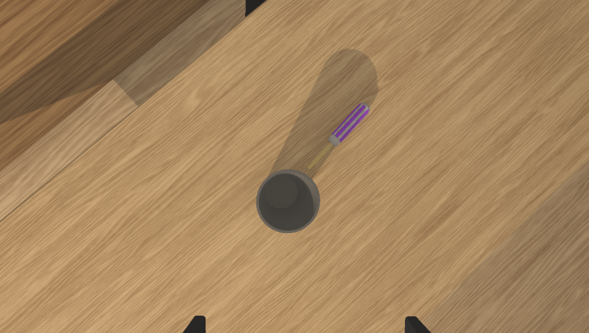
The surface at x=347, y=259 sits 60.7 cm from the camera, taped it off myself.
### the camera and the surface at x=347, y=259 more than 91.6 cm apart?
Nope.

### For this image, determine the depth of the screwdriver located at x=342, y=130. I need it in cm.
Depth: 56.8 cm.

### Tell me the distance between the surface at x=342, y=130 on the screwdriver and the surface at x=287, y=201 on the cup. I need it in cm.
Straight line: 15.4 cm.

